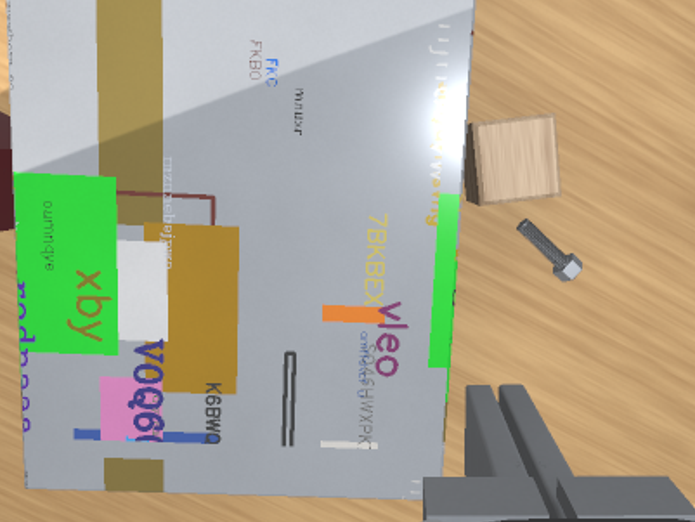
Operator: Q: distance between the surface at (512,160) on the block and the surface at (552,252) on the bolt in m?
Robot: 0.038 meters
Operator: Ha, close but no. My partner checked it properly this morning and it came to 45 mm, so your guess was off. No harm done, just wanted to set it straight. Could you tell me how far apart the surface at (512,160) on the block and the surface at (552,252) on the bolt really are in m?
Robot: 0.045 meters
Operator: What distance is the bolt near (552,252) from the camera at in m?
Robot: 0.187 meters
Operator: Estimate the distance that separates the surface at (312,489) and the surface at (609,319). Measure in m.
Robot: 0.127 meters
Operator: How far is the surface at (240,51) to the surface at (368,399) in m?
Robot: 0.107 meters
